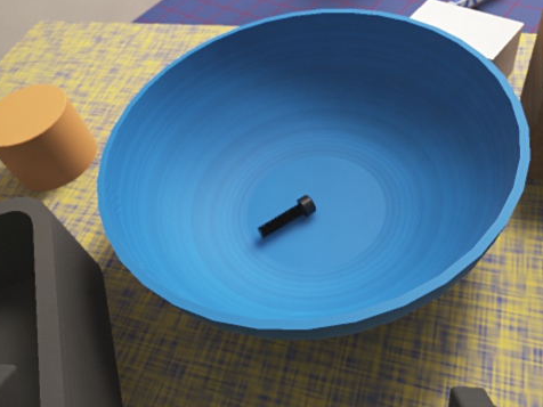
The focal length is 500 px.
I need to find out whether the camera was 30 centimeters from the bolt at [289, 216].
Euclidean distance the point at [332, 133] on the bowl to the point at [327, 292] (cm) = 9
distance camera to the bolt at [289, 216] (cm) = 23
